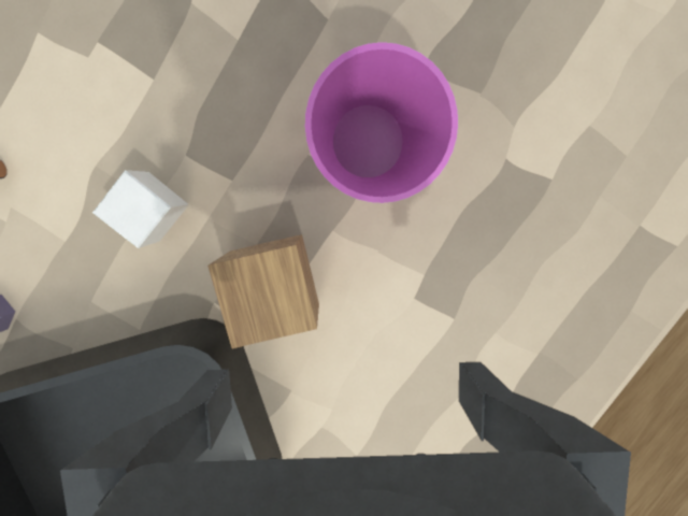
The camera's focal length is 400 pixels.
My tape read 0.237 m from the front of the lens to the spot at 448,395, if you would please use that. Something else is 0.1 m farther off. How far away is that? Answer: It works out to 0.337 m.
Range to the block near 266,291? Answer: The depth is 0.18 m.
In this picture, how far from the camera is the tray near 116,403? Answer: 0.228 m.
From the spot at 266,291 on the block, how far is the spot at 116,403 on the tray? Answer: Straight line: 0.127 m.
